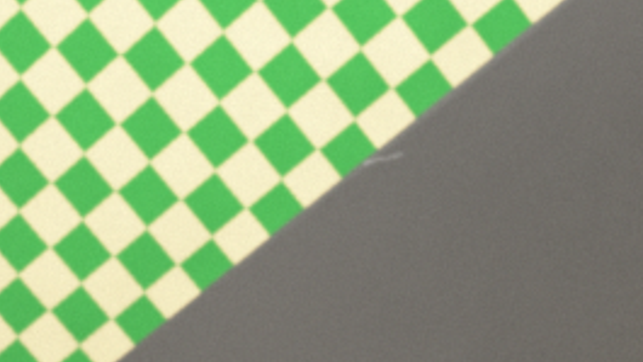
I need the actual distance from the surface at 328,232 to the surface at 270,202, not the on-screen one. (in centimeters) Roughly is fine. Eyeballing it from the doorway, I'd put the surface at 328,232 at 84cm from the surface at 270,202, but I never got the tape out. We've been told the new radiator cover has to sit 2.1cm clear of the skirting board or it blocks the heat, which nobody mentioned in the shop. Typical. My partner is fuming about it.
81

